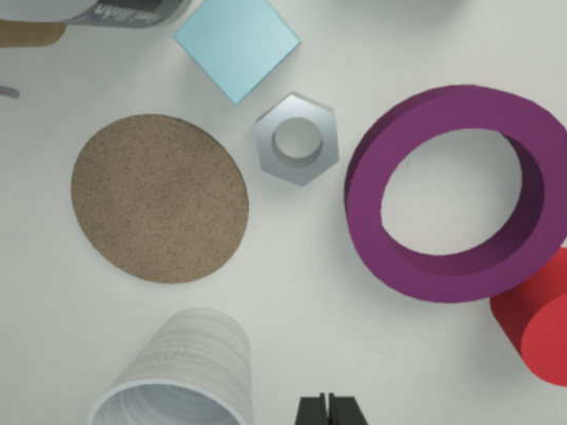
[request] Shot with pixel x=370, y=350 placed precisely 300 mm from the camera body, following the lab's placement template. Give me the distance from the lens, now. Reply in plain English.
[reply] Seen from the camera, pixel x=370, y=350 lies at a depth of 300 mm.
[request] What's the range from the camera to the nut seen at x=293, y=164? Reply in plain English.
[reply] Measured from the camera, the nut seen at x=293, y=164 is 237 mm away.
